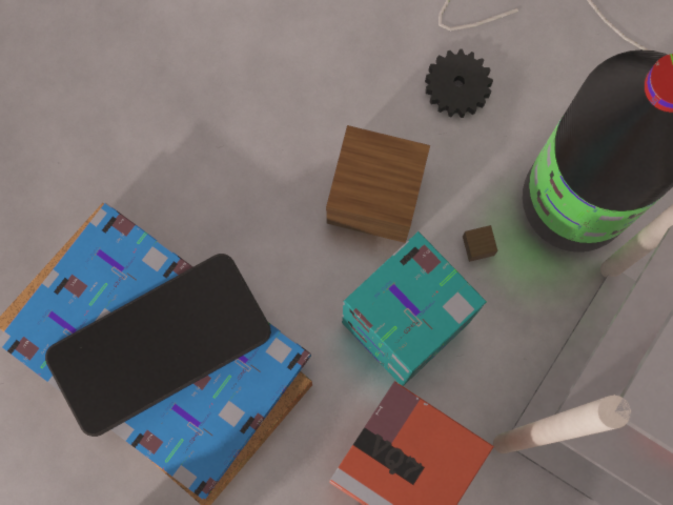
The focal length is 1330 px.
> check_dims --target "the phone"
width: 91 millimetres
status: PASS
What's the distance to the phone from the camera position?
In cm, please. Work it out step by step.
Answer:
Physical size = 9.1 cm (from the question)
Edges: (132, 299), (182, 389)
Size in pixels = sqrt((182 - 132)^2 + (389 - 299)^2) = 103 px
Depth = focal length * physical size / size in pixels = 1330 * 9.1 / 103 = 117.5 cm
